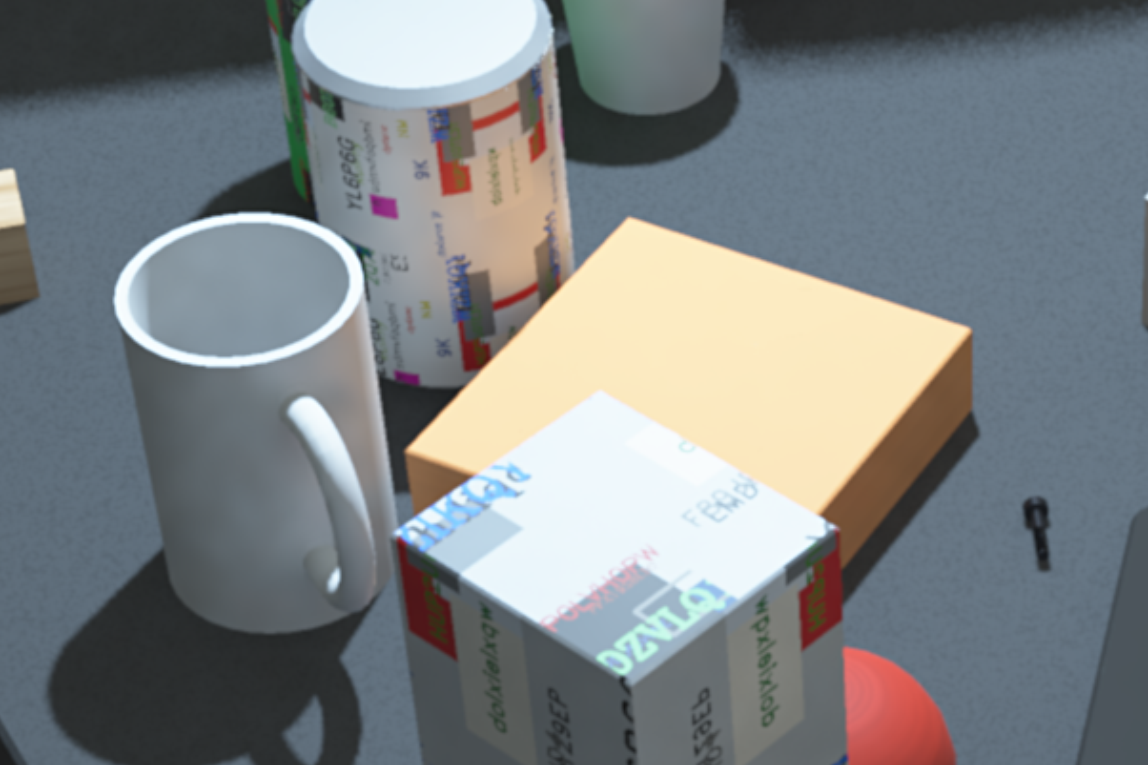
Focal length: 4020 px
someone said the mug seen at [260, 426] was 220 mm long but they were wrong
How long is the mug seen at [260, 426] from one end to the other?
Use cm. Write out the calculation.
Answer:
Distance: about 112.0 cm
Edge pixels: (224, 218), (305, 628)
Size in the image = sqrt((305 - 224)^2 + (628 - 218)^2) = 418 px
Physical size = distance * size in the image / focal length = 112.0 * 418 / 4020 = 11.6 cm
